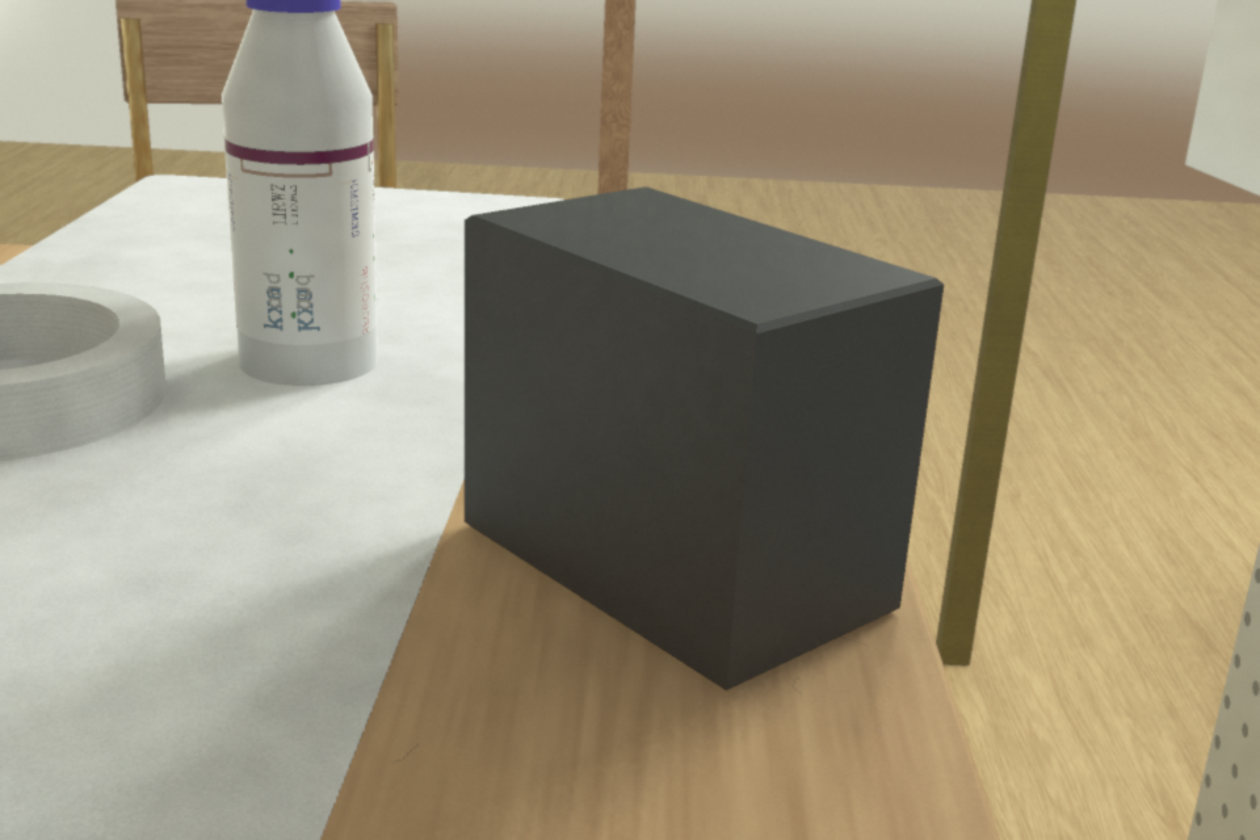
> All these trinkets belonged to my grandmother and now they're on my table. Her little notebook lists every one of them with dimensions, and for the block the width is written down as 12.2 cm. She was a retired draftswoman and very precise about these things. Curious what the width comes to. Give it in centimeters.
12.2 cm
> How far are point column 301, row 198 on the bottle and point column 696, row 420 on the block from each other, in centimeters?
20.7 cm
